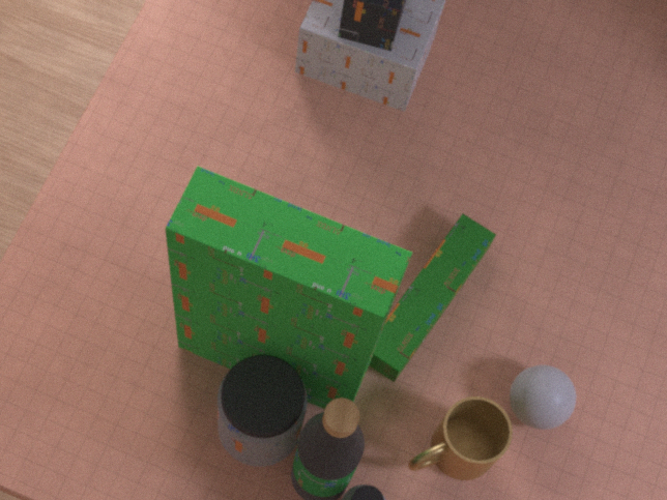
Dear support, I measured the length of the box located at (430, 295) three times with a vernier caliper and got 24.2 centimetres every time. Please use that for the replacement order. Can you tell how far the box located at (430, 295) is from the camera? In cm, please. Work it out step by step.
Real size ≈ 24.2 cm (from the question)
Edges: (376, 370), (479, 224)
Apparent size = √((479 − 376)² + (370 − 224)²) = 179 px
Focal length ≈ 1140 px
Distance from the camera = focal length × real size ÷ apparent size = 1140 × 24.2 ÷ 179 = 154.1 cm
